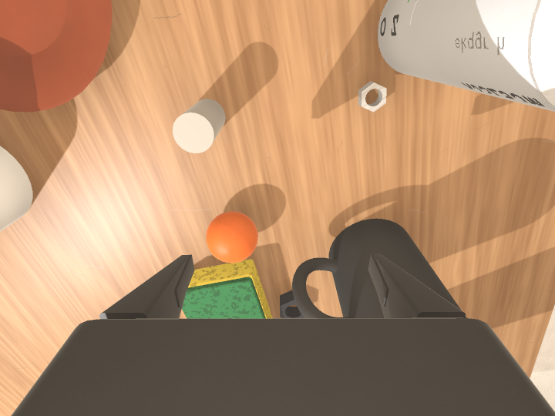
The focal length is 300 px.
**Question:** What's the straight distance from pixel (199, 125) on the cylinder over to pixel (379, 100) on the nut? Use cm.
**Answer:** 11.8 cm

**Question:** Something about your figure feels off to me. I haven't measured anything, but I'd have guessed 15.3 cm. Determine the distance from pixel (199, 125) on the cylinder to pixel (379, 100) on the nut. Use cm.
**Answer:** 11.8 cm

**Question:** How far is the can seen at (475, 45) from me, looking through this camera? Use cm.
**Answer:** 9.6 cm

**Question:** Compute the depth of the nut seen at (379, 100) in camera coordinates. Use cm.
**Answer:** 20 cm

